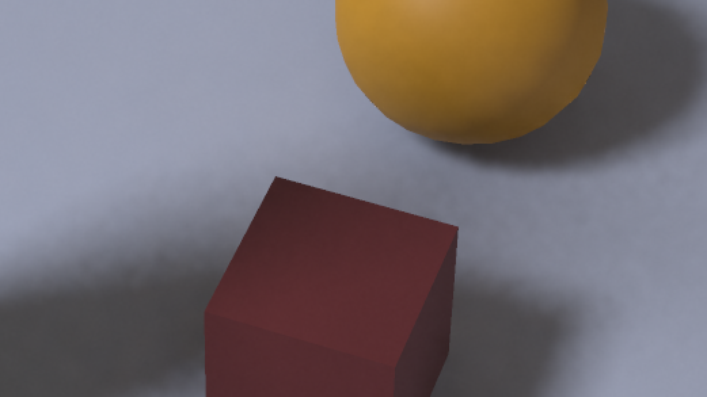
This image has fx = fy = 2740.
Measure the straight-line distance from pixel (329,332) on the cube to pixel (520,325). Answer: 8.1 centimetres
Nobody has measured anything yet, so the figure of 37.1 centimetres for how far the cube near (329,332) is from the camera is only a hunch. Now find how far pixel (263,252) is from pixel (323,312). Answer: 2.3 centimetres
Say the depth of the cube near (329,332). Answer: 63.6 centimetres
